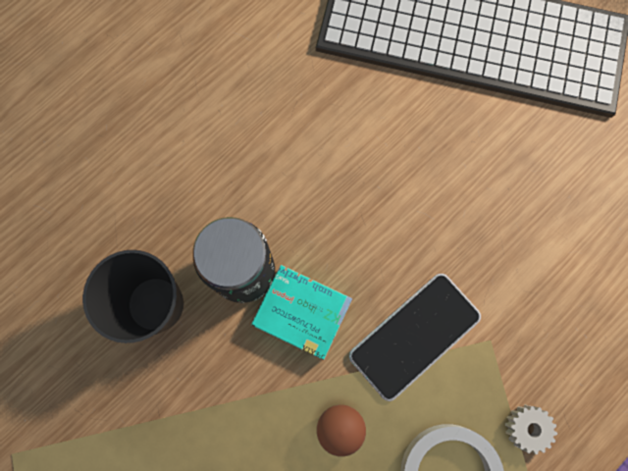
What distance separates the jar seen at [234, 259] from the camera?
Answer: 55.7 cm
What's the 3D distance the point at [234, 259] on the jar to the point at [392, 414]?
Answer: 25.1 cm
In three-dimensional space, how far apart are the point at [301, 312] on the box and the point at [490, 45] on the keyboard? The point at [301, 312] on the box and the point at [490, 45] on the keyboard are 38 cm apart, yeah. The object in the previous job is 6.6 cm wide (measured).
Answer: 38 cm
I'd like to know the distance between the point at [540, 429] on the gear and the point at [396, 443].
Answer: 14.8 cm
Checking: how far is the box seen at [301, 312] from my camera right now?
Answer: 64.5 cm
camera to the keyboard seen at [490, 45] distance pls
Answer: 71.7 cm
